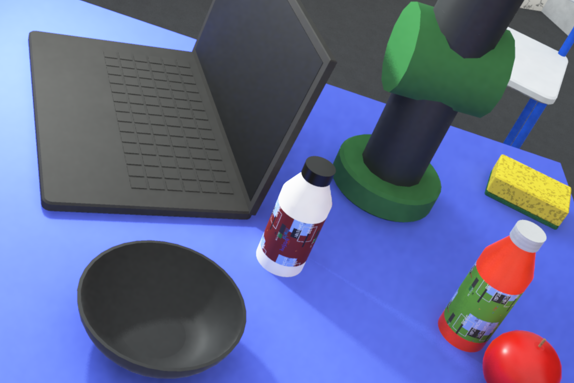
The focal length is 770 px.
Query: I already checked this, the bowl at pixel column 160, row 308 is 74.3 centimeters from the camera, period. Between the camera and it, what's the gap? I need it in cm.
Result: 74.3 centimeters, as you mentioned.
